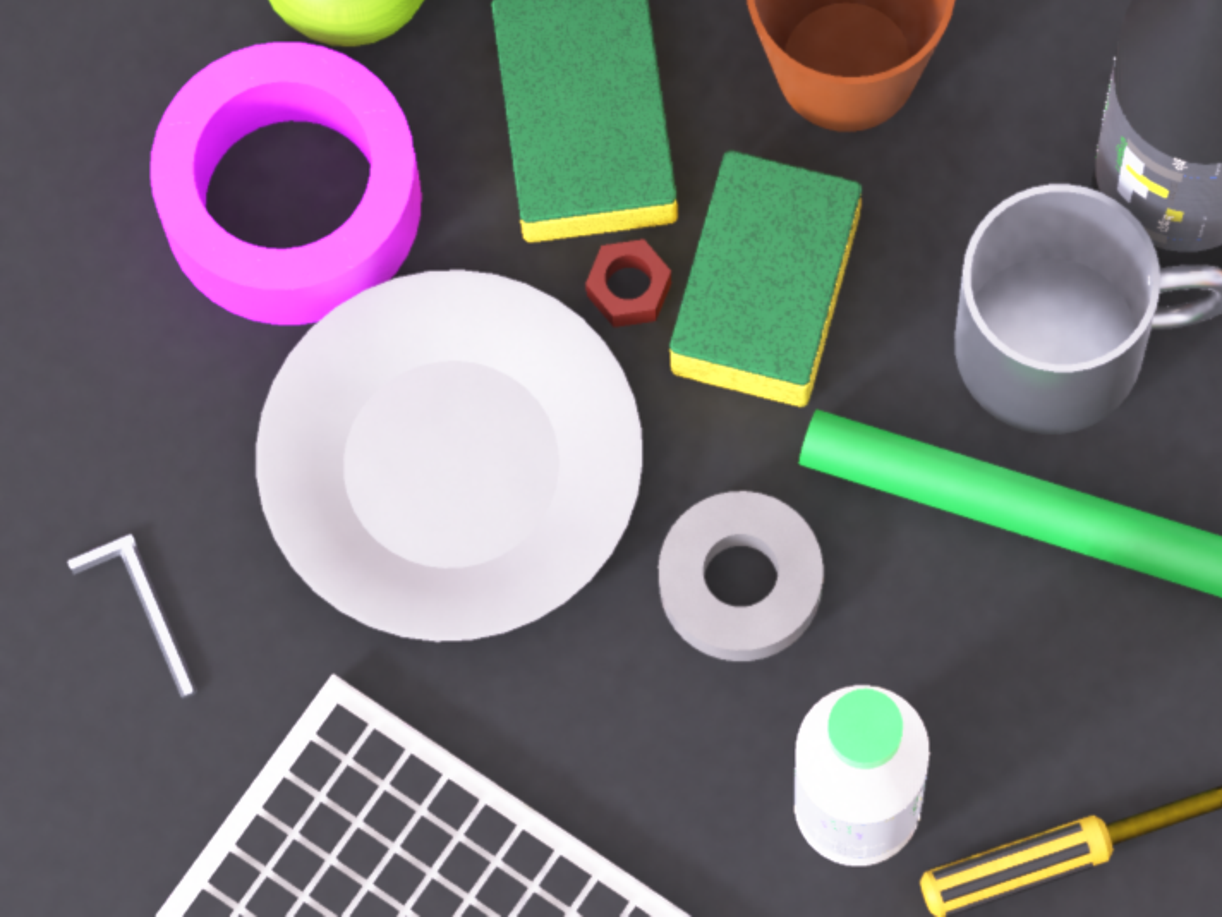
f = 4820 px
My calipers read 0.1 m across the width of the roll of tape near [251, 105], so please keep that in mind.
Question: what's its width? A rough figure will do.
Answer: 0.1 m

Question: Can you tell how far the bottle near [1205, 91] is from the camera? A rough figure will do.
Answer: approximately 1.7 m

